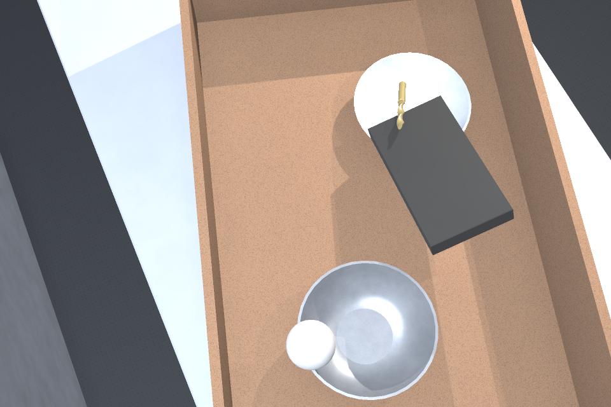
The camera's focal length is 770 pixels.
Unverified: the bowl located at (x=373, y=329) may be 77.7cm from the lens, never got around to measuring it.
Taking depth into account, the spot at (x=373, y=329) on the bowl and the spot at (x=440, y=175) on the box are 19cm apart.
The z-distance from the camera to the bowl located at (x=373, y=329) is 87.4cm.
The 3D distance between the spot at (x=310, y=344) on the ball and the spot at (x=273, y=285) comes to 13.7cm.
